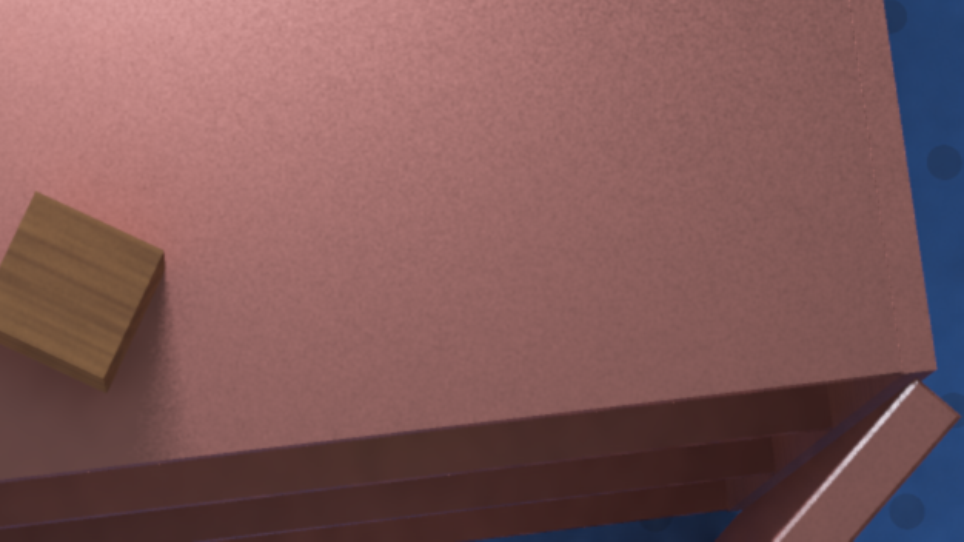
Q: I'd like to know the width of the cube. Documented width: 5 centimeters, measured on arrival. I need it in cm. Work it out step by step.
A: True span = 5.0 cm (your figure)
No estimate is needed, so the answer is 5.0 cm.
